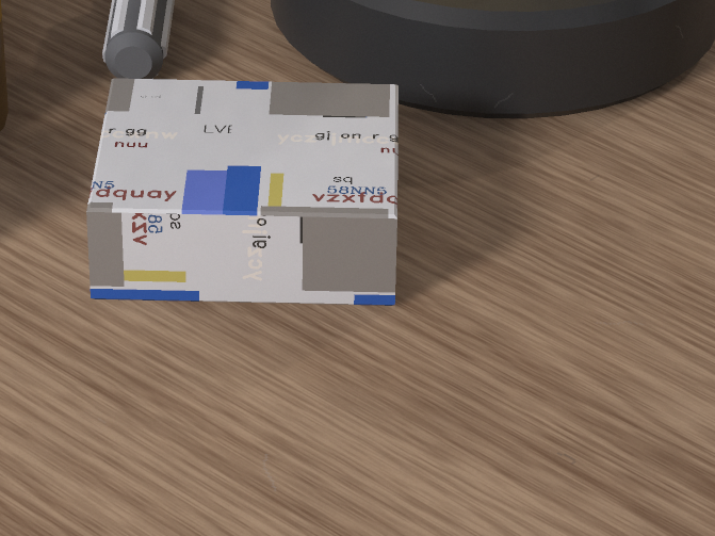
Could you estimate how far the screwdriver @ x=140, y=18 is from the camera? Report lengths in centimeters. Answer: The screwdriver @ x=140, y=18 sits about 77.4 cm away.
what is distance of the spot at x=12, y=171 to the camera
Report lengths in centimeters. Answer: Somewhere near 73.6 cm.
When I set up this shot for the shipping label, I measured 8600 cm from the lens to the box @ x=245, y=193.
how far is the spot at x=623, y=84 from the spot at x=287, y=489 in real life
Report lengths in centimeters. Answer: Roughly 20.2 cm in a straight line.
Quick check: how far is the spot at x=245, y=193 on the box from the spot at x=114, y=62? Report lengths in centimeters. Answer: ~11.1 cm
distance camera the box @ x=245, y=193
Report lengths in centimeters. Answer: About 67.6 cm, going by the photo. Is 8600 cm a typo?
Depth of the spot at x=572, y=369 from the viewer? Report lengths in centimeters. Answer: Its depth is about 66.2 cm.
